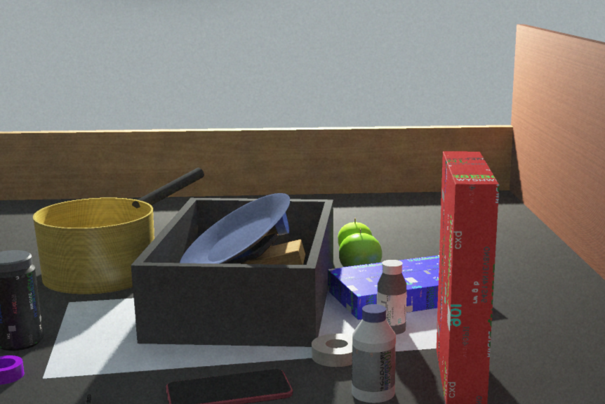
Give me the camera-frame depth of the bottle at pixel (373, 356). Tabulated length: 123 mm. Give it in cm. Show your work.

Actual size ≈ 12.3 cm (as stated)
Edges: (374, 304), (374, 402)
Size in pixels = 402 - 304 = 98 px
Focal length ≈ 870 px
Distance = focal length · actual size / size in pixels = 870 · 12.3 / 98 = 109.2 cm
